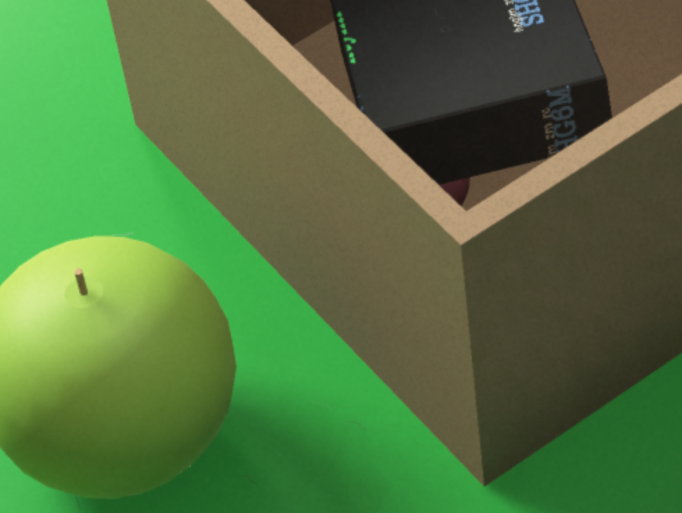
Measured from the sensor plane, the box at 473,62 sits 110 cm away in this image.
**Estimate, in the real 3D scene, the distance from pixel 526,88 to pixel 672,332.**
11.6 cm

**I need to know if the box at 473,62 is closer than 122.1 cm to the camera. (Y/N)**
Y

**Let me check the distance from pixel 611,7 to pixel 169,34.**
23.1 cm

